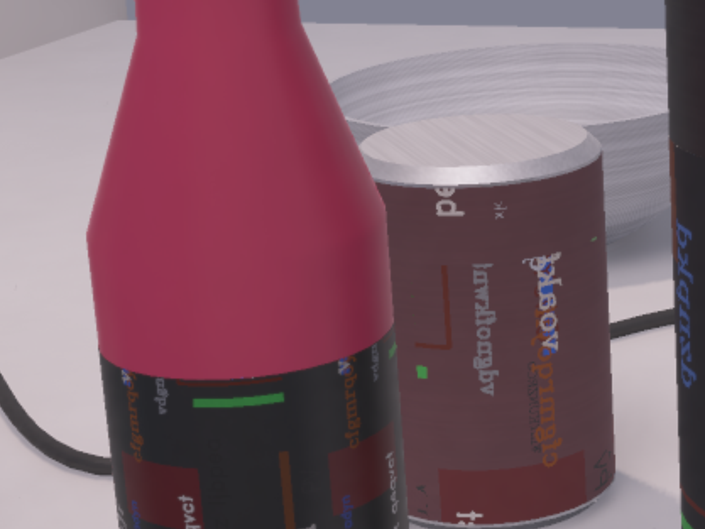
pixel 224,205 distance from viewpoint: 38.2 cm
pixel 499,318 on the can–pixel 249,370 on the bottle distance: 18.6 cm
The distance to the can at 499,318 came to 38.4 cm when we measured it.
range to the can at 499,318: 38.4 cm
